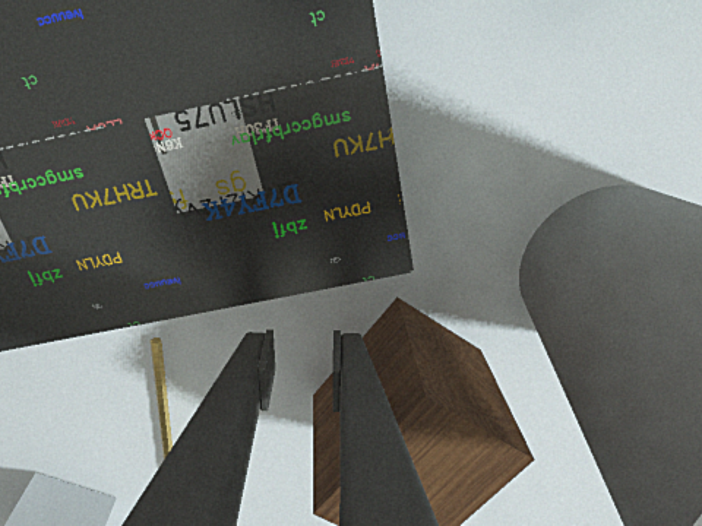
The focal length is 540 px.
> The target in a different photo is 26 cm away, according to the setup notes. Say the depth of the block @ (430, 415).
13.9 cm
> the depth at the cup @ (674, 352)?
10 cm
